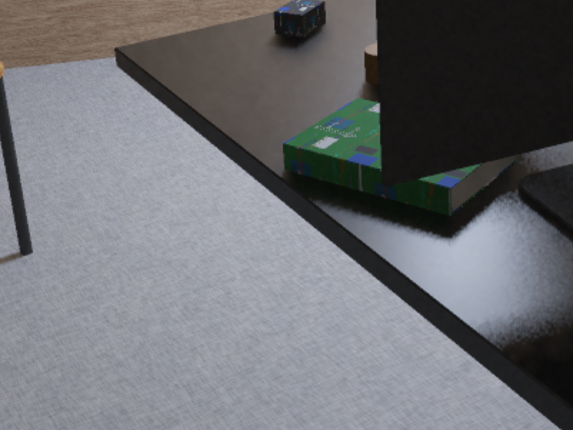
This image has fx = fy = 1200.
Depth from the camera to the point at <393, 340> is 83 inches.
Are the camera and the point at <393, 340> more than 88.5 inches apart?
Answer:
no
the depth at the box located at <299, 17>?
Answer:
It's 58 inches away.
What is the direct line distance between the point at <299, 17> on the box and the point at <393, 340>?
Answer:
It comes to 31.7 inches.
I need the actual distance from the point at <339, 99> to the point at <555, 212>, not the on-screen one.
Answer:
It comes to 13.7 inches.
